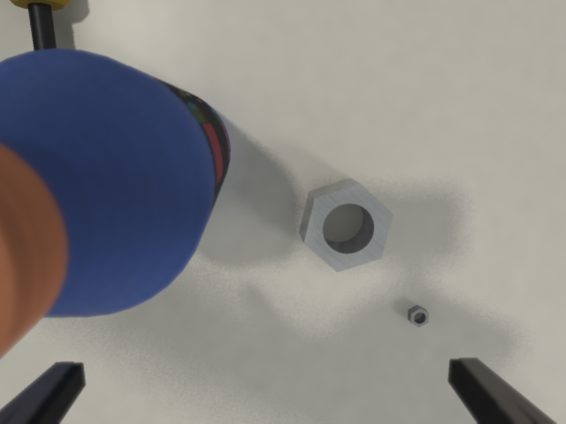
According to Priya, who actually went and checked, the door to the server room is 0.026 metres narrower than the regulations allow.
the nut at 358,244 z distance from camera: 0.22 metres
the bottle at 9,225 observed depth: 0.04 metres
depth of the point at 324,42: 0.21 metres
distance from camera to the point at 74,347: 0.23 metres
